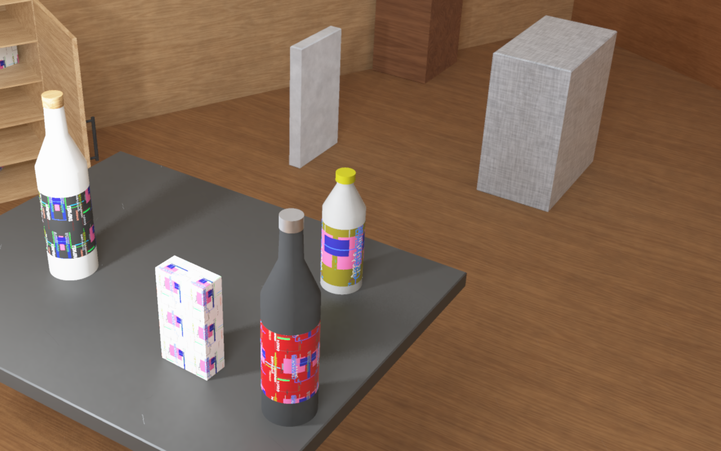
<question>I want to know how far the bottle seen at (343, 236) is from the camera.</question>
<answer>~1.5 m</answer>
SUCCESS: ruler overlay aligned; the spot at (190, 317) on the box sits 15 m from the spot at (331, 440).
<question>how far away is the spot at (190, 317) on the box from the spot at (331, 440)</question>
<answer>It looks closer to 1.11 m, so I'd double-check that 15 m.</answer>
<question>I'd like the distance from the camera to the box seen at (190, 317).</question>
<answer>~1.32 m</answer>
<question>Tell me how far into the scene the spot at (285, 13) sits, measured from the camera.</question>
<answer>~3.96 m</answer>
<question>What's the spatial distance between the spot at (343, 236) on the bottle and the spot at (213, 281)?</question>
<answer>~0.27 m</answer>
